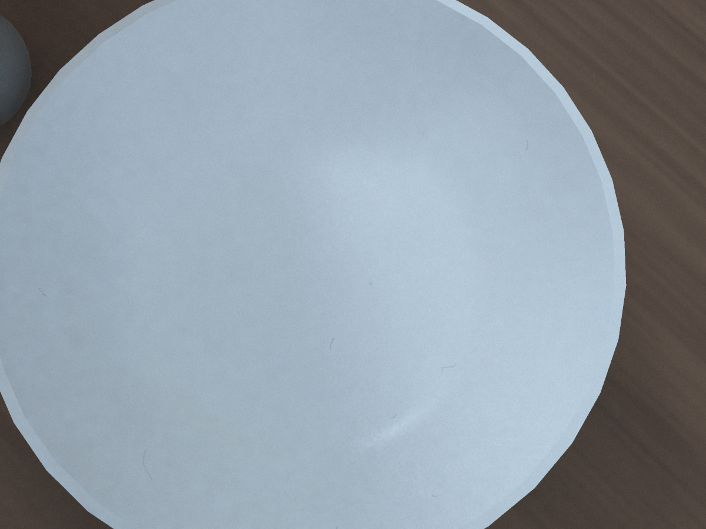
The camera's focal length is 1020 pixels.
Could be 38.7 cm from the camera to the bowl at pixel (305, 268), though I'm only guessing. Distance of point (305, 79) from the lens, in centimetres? Around 31.3 cm.
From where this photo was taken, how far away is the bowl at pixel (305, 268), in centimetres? That's 30.6 cm.
